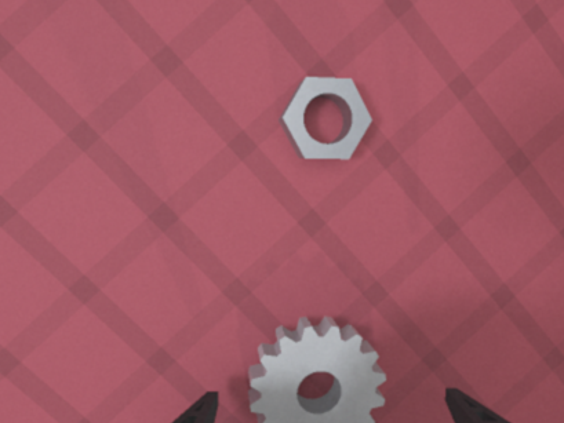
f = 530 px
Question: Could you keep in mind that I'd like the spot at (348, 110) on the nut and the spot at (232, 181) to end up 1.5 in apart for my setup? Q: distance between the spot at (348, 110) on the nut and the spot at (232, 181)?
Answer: 1.8 in

